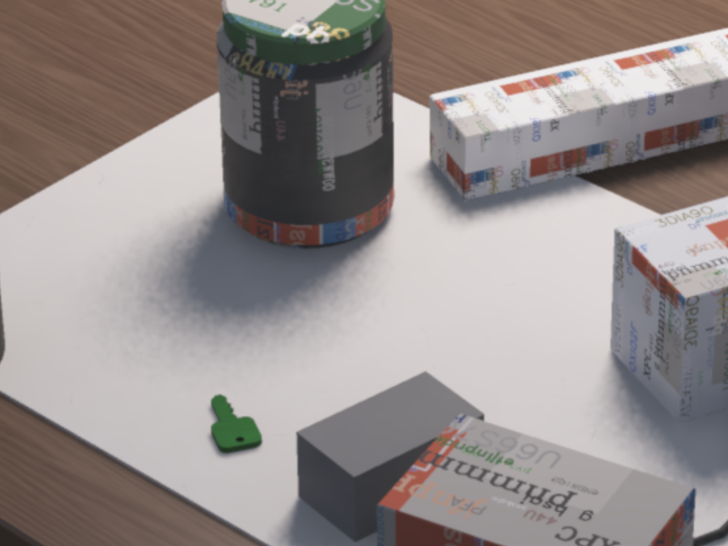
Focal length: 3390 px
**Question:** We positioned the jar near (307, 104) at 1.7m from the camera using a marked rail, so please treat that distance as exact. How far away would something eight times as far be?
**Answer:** 13.6m

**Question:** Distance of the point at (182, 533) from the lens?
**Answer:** 1.57m

